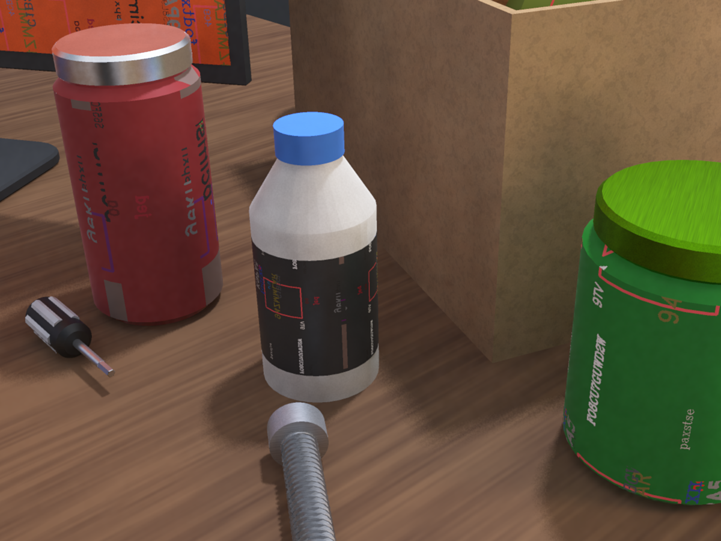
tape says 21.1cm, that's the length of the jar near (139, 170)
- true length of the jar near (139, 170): 21.1cm
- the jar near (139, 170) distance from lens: 59.4cm
